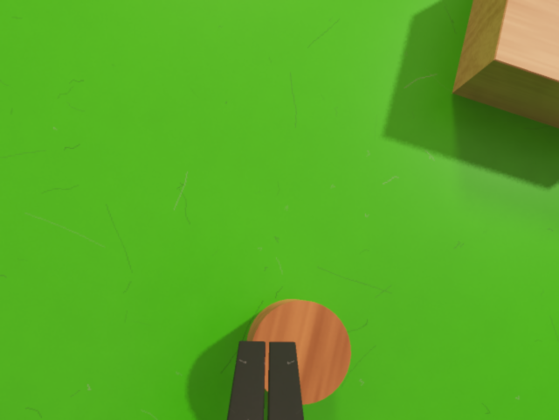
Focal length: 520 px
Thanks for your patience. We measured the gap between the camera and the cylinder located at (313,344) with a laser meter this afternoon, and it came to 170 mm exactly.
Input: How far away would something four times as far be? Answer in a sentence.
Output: Going by the figure you gave, it's 680 mm.
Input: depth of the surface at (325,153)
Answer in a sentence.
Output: In camera coordinates, the surface at (325,153) has a depth of 202 mm.
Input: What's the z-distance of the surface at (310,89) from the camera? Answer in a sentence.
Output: The distance between the lens and the surface at (310,89) is 205 mm.
